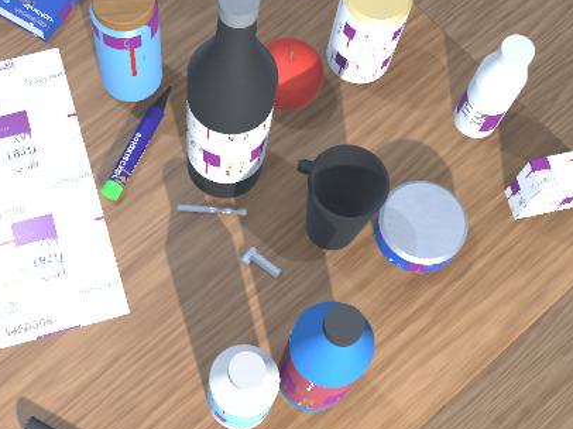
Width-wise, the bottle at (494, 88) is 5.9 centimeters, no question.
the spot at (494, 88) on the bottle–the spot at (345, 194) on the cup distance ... 23.2 centimeters
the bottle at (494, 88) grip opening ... 5.9 centimeters
